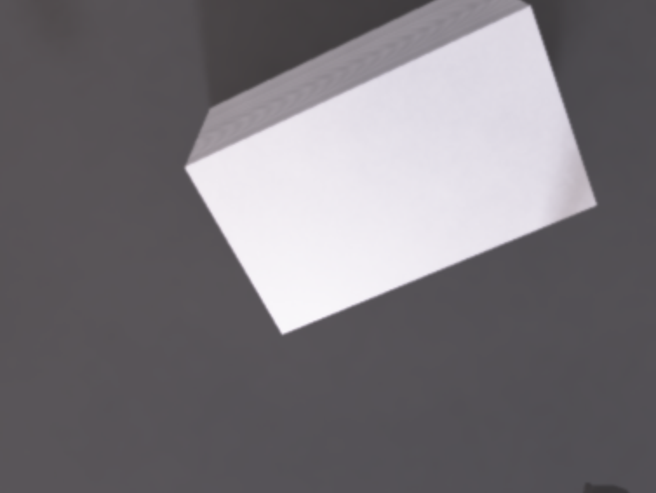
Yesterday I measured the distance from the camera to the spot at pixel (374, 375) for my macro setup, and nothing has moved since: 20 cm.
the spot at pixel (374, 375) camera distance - 20 cm
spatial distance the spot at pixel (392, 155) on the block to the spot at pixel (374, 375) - 8 cm
